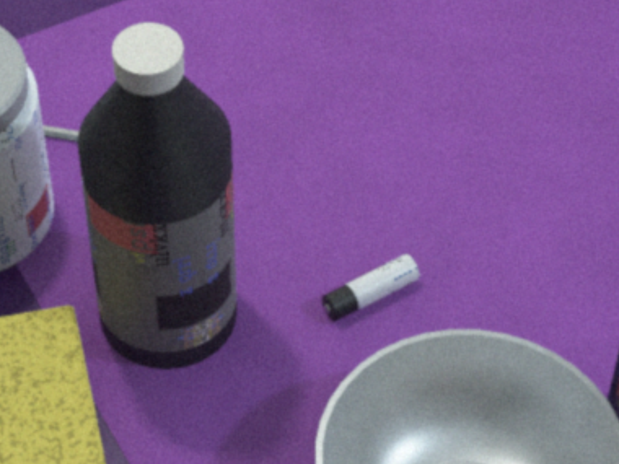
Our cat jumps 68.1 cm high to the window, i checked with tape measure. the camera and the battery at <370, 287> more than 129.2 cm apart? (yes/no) no
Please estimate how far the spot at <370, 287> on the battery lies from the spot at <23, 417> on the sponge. roughly 18.7 cm
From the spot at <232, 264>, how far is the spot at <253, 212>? About 9.1 cm, straight-line.
